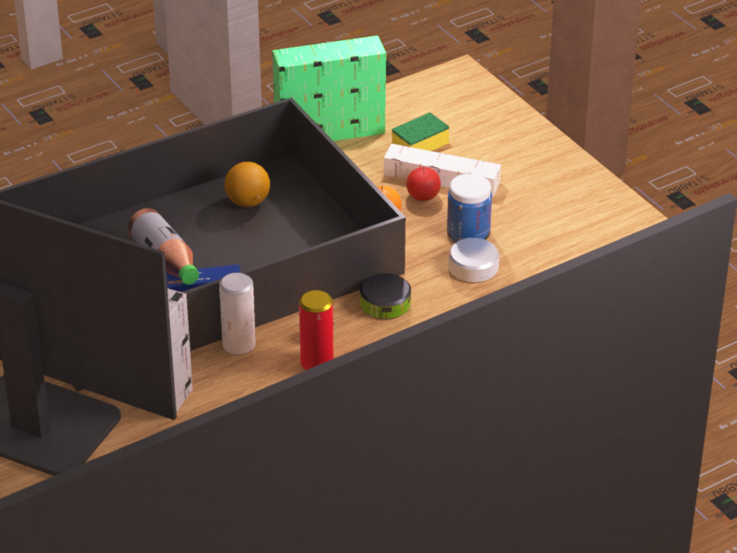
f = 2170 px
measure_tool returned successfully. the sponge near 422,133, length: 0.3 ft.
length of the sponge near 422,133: 0.3 ft
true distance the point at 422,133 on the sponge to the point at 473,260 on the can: 1.1 ft
